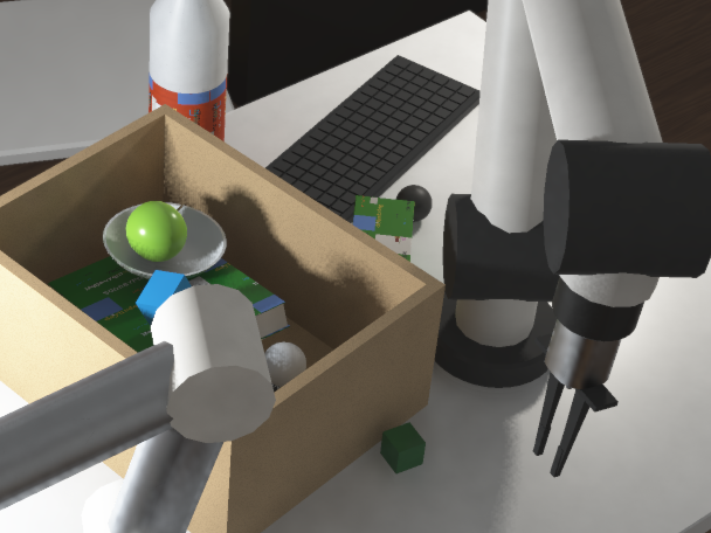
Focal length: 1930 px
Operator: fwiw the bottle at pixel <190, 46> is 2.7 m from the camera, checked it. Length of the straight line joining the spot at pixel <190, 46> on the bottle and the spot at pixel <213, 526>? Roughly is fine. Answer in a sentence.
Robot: The straight-line distance between the spot at pixel <190, 46> on the bottle and the spot at pixel <213, 526> is 0.7 m.
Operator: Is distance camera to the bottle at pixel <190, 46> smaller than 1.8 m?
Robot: no
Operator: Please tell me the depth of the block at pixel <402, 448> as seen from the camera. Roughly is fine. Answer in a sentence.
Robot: The z-distance from the camera to the block at pixel <402, 448> is 2.5 m.
